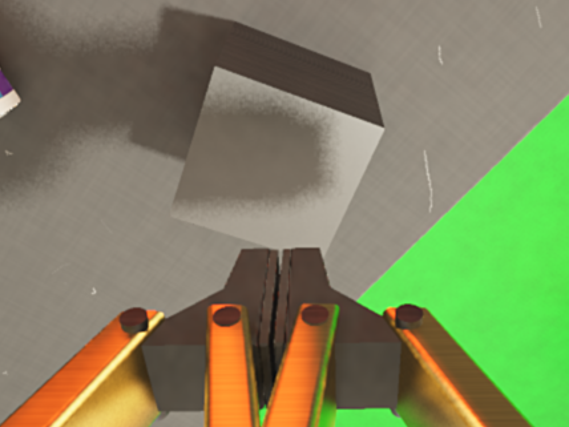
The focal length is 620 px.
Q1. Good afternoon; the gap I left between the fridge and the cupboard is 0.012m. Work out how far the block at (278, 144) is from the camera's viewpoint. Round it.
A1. 0.16m.

